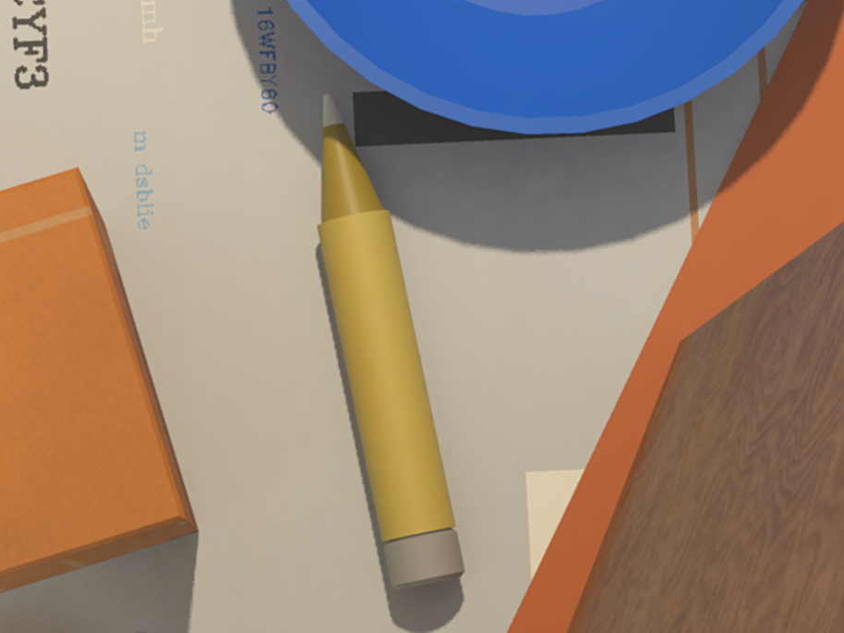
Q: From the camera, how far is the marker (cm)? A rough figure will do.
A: about 63 cm
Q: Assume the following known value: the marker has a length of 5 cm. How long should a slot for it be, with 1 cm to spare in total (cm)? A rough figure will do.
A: 6 cm
